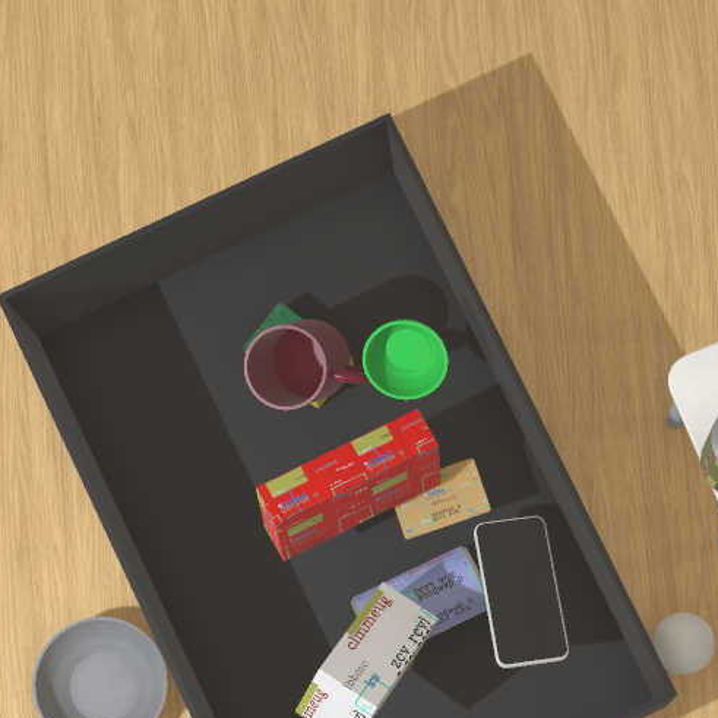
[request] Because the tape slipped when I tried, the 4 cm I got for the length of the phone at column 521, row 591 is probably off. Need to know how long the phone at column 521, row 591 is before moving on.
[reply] 14 cm
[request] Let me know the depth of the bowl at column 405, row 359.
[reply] 235 cm
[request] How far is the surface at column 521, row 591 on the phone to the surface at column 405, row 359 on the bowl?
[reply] 24 cm
